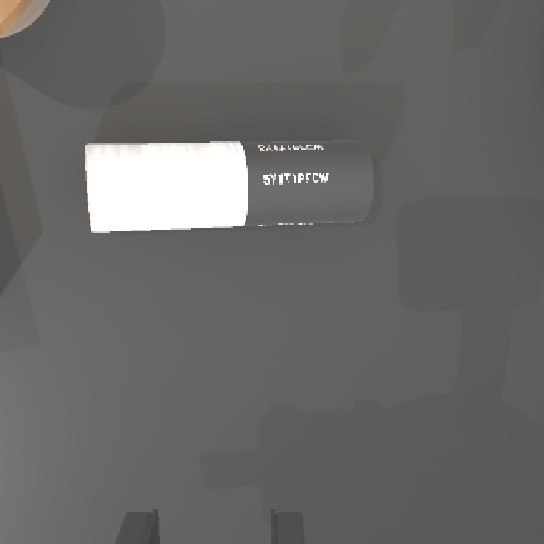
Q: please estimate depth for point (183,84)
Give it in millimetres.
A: 172 mm
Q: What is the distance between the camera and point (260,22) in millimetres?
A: 171 mm
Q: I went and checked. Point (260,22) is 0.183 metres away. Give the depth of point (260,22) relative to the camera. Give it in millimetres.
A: 183 mm
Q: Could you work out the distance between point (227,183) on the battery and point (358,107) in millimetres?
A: 50 mm
